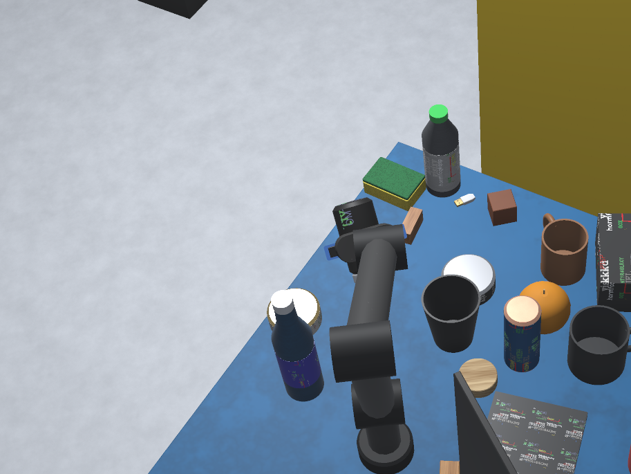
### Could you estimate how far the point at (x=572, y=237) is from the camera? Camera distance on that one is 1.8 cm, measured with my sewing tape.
That 1.8 cm doesn't fit this picture. I'd estimate 1.8 m.

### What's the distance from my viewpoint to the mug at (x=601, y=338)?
I'd say 1.8 m.

